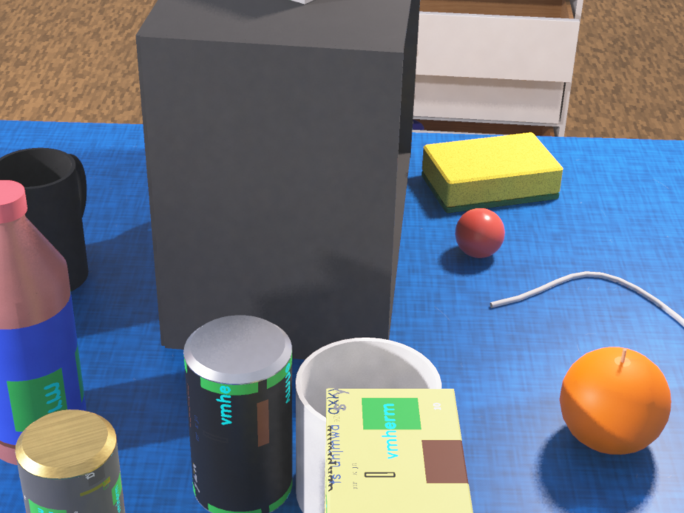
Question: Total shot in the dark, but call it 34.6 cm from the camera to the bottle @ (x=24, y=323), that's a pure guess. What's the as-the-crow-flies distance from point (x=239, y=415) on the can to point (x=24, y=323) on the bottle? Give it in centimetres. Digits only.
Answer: 15

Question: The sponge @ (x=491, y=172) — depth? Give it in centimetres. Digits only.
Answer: 107.5

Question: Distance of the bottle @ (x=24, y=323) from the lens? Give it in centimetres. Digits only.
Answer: 73.2

